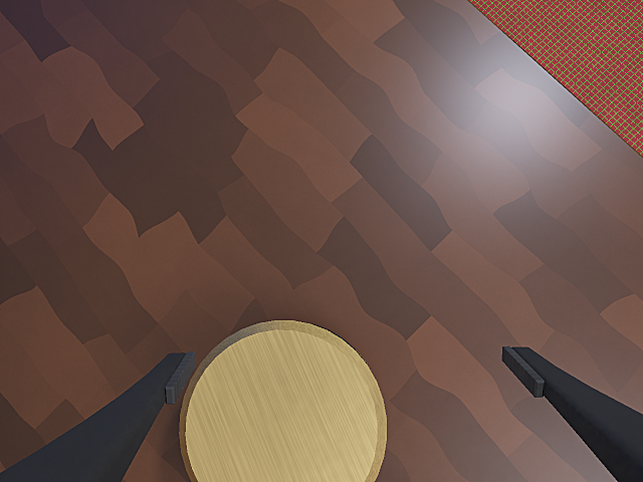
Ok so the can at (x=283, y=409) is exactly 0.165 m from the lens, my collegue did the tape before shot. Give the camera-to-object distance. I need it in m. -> 0.165
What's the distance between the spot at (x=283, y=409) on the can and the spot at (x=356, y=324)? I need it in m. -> 0.046
